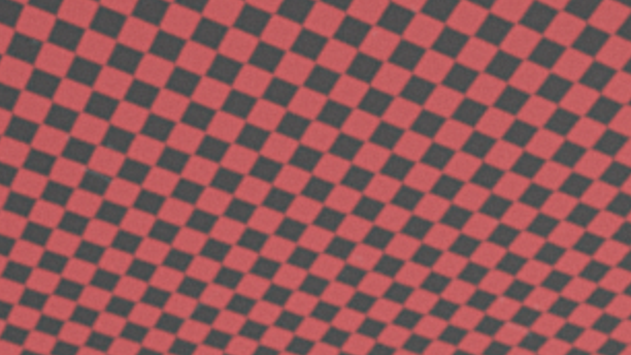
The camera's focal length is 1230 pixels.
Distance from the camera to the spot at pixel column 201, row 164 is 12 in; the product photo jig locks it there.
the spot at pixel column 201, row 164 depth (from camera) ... 12 in
